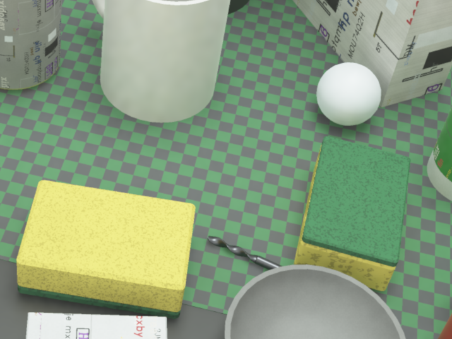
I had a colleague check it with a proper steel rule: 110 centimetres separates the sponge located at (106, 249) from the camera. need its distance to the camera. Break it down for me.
Distance from the camera = 110.0 cm (your figure)
So the depth is 110.0 cm.
